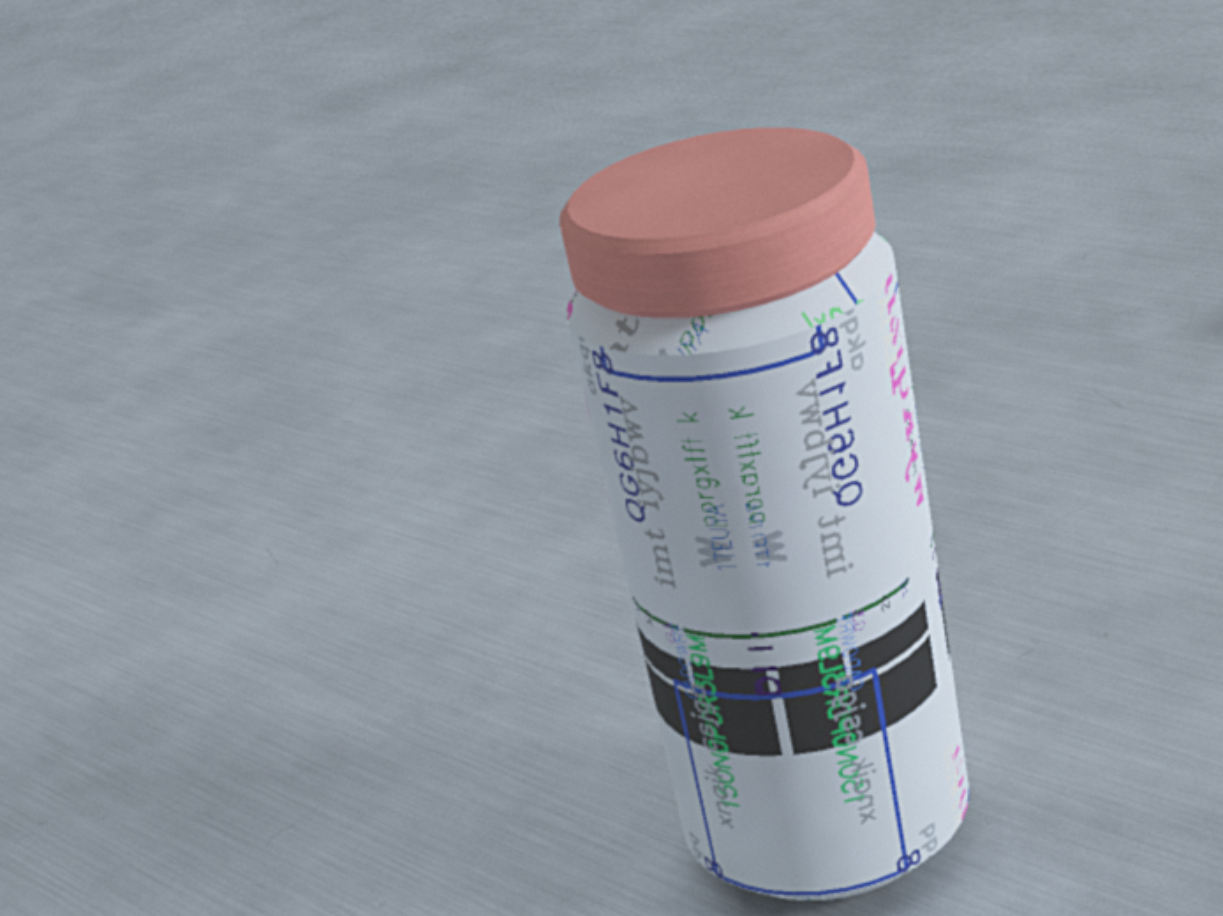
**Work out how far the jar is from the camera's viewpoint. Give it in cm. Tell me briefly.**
The camera is separated from the jar by 38.1 cm.

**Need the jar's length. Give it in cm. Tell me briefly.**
The overall length of the jar works out to 15.3 cm.

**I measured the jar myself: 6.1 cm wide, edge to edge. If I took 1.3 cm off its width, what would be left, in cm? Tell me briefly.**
That comes to 4.8 cm.

